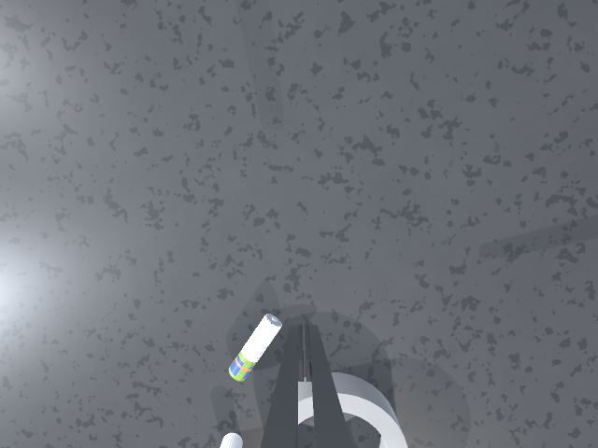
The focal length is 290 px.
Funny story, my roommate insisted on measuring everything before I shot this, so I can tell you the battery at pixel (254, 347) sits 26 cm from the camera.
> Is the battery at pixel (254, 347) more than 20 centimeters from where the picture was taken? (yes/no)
Yes.
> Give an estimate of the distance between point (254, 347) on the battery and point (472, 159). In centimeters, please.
25.7
